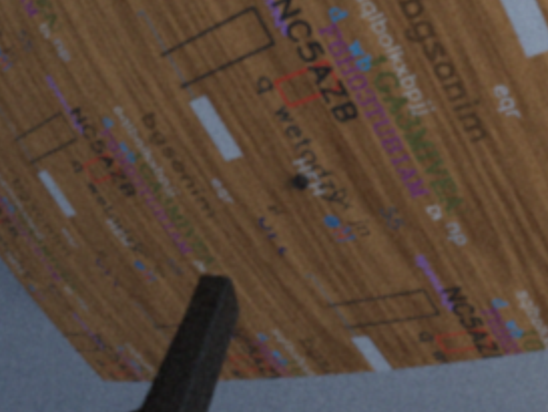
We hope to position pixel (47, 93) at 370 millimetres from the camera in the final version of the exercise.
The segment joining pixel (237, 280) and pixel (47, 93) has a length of 282 millimetres.
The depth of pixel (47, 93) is 670 millimetres.
